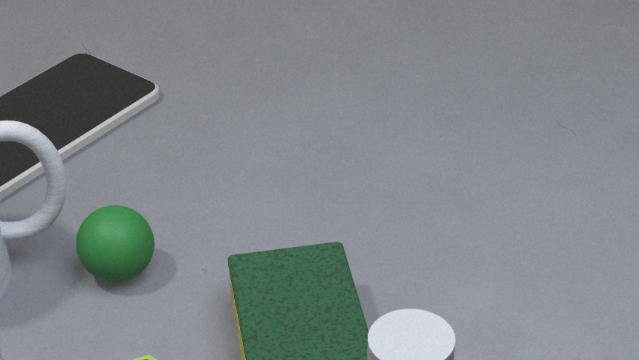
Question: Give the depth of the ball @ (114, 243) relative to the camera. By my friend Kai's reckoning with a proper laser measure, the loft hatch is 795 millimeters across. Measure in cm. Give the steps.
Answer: Actual size: about 3.9 cm
Endpoints: (87, 216), (142, 270)
Size in pixels = sqrt((142 - 87)^2 + (270 - 216)^2) = 77 px
Focal length: about 1250 px
Distance from the camera = focal length * actual size / size in pixels = 1250 * 3.9 / 77 = 63.3 cm
